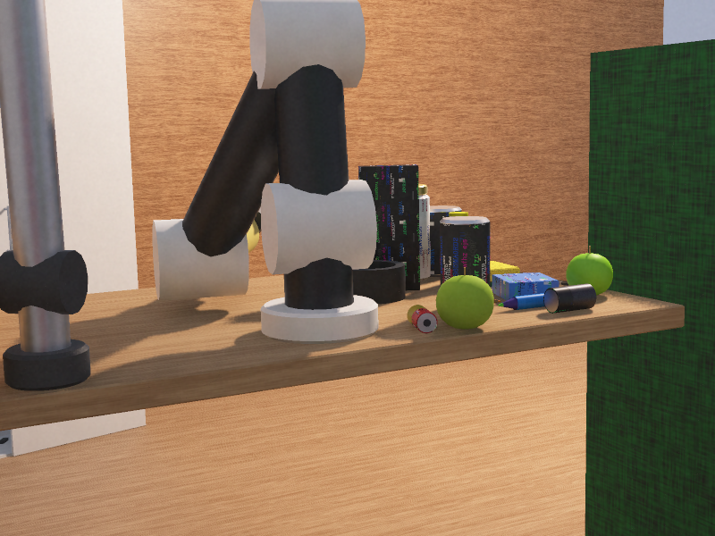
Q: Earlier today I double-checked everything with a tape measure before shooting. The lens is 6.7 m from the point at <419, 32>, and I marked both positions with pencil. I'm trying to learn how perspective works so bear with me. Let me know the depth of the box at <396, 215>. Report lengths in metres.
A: The depth is 2.016 m.
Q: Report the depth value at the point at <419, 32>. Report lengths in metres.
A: Depth: 6.7 m.
